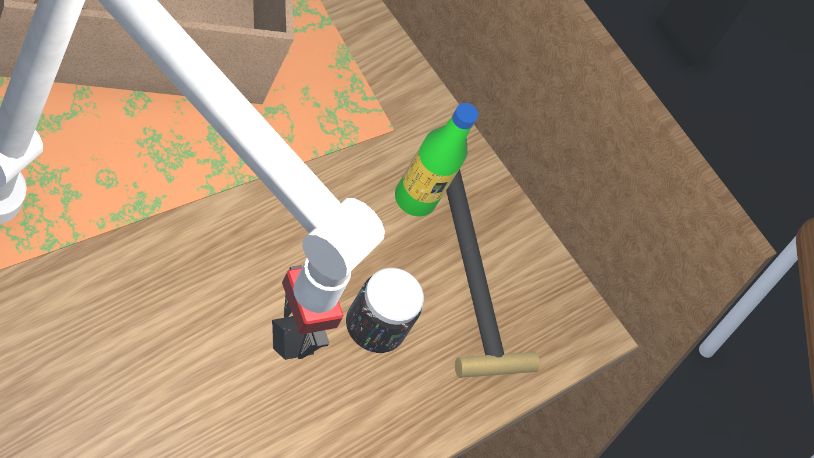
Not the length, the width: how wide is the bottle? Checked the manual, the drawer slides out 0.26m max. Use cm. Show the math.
Distance ≈ 368.4 cm
Edge pixels: (419, 146), (458, 170)
Apparent span = √((458 − 419)² + (170 − 146)²) = 46 px
Focal length ≈ 2800 px
Real span = distance × apparent span / focal length = 368.4 × 46 / 2800 = 6.1 cm
